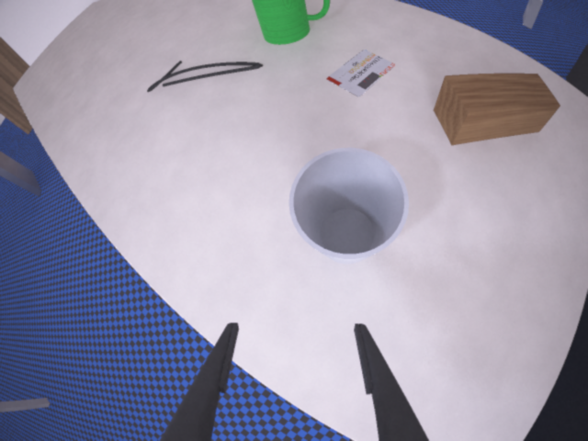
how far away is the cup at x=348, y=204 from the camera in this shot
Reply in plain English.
Roughly 10 inches.
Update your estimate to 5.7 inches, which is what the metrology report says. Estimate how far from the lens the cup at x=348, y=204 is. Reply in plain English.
No need to estimate: it's 5.7 inches.
